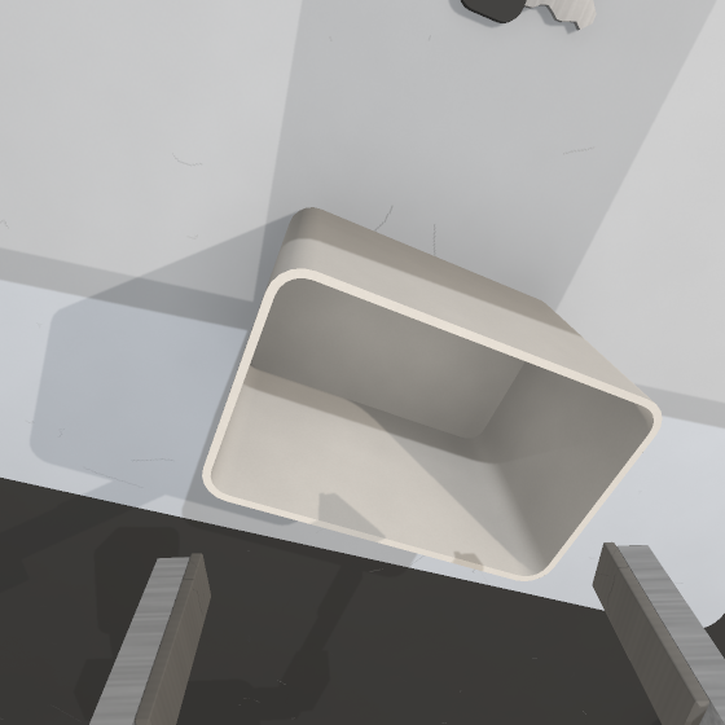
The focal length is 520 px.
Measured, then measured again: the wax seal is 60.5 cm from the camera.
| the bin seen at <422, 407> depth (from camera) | 23.2 cm. |
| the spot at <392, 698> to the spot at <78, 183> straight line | 33.4 cm. |
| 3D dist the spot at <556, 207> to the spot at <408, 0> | 8.8 cm. |
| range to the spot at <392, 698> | 33 cm. |
